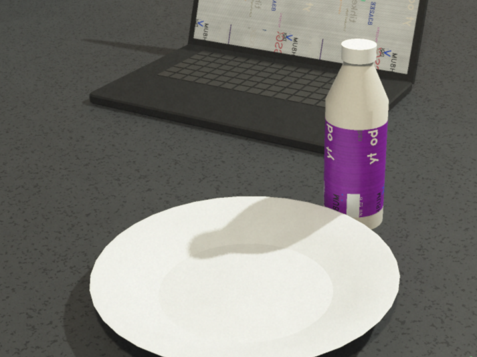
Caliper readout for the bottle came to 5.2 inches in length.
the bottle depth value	24.4 inches.
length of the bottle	5.2 inches.
